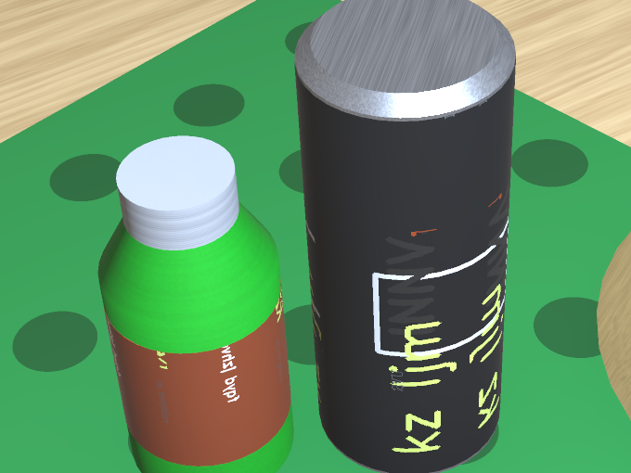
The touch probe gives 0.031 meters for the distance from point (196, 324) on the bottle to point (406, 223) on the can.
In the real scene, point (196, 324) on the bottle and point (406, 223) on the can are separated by 0.031 meters, point to point.
